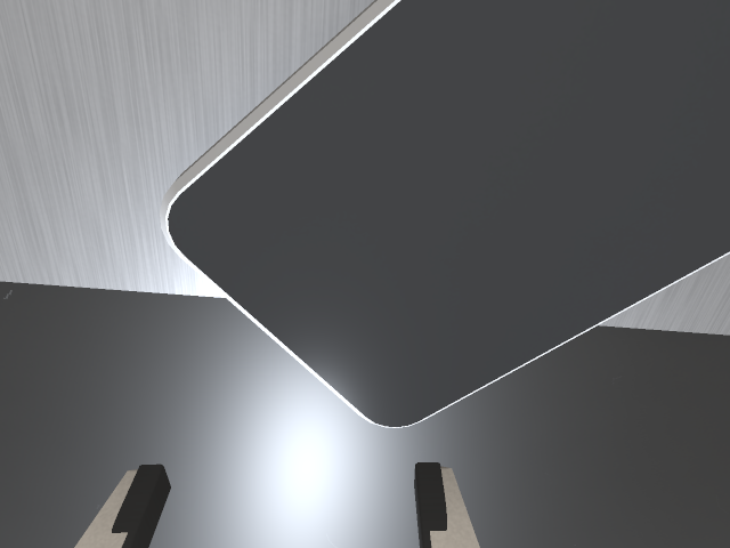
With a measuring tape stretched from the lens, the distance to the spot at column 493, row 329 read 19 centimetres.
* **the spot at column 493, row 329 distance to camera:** 19 centimetres
